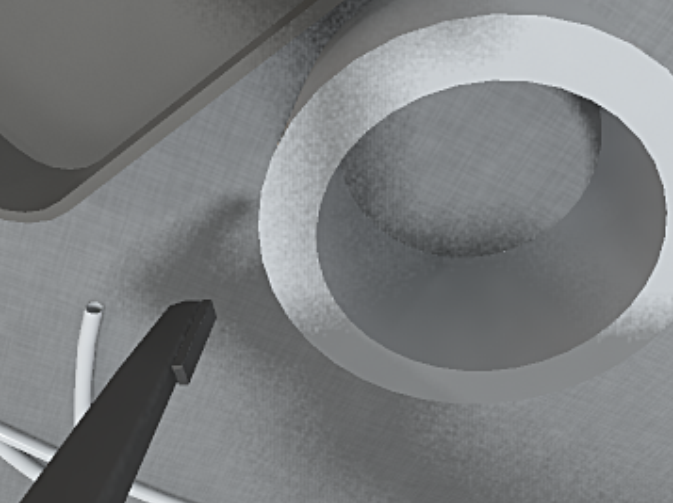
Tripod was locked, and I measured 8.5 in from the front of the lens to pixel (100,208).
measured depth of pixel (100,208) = 8.5 in
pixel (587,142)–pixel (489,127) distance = 1.3 in
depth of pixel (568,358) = 6.4 in
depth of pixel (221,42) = 6.8 in
